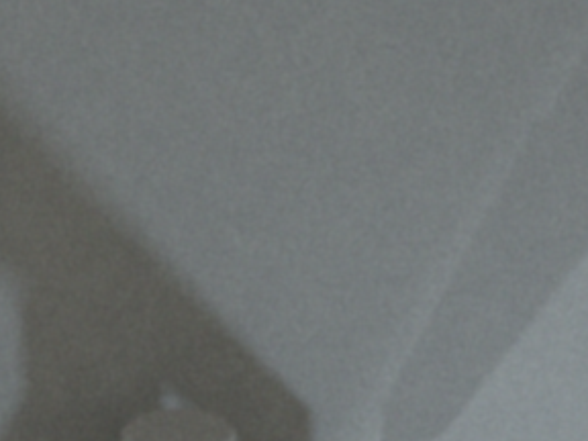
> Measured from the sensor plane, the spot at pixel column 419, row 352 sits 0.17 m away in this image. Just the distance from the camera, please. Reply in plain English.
0.17 m.
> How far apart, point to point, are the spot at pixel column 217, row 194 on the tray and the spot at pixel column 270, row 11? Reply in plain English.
0.03 m
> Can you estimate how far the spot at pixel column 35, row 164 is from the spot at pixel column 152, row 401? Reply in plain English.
0.046 m
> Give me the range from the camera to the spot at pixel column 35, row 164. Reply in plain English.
It's 0.155 m away.
